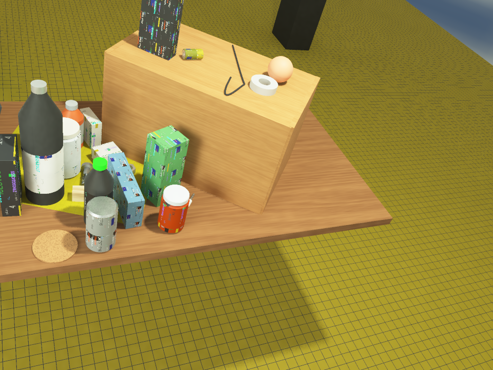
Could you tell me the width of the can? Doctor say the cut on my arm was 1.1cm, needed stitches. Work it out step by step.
Distance from the camera ≈ 101.5 cm
Endpoints: (85, 223), (116, 224)
Size in the image = √((116 - 85)² + (224 - 223)²) = 31 px
Focal length ≈ 470 px
Real size = distance from the camera × size in the image / focal length = 101.5 × 31 / 470 = 6.7 cm
